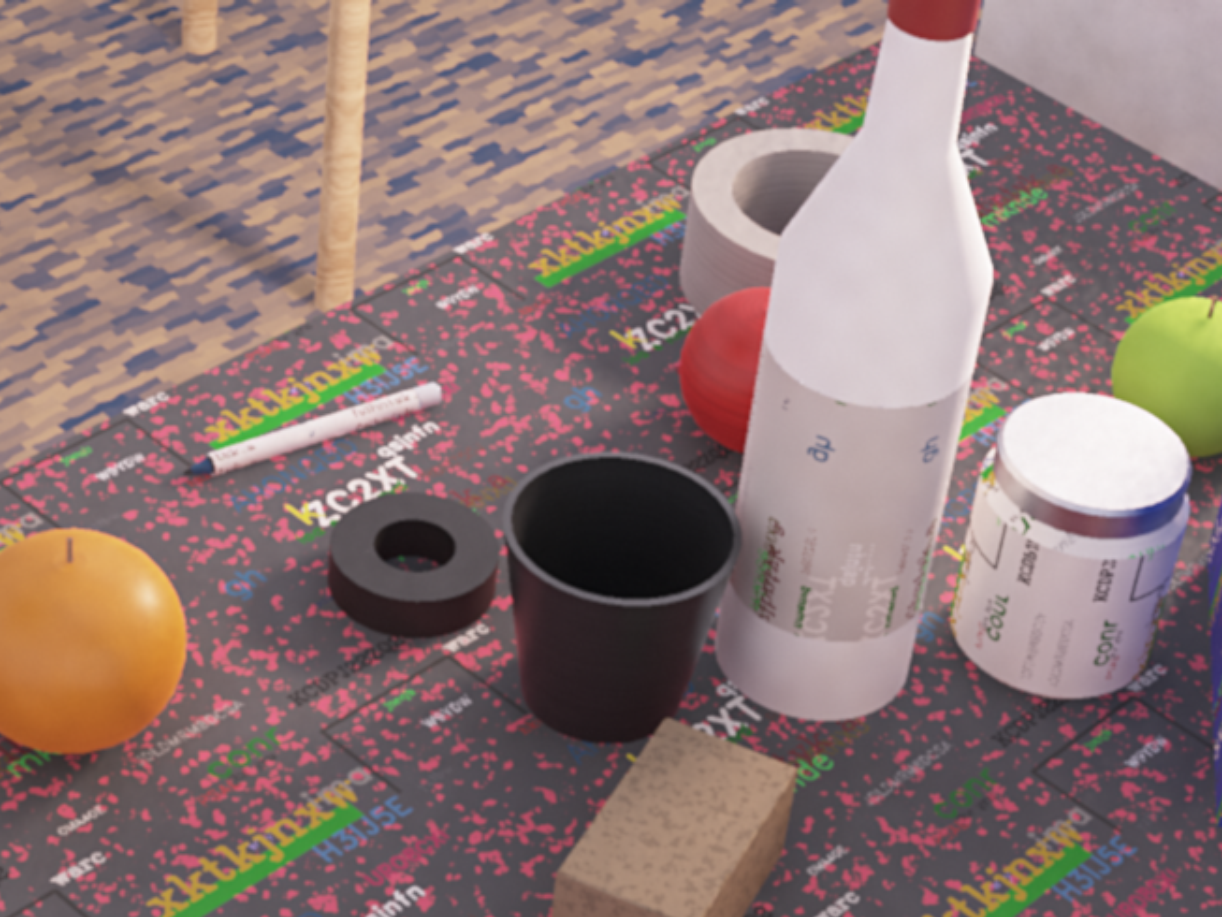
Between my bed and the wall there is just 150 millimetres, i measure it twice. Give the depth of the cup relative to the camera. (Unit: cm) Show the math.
True span ≈ 7.9 cm
Opposite edges: (507, 555), (707, 634)
Span in the image = √((707 - 507)² + (634 - 555)²) = 215 px
Focal length ≈ 3200 px
Distance from the camera = focal length × true span / span in the image = 3200 × 7.9 / 215 = 117.6 cm
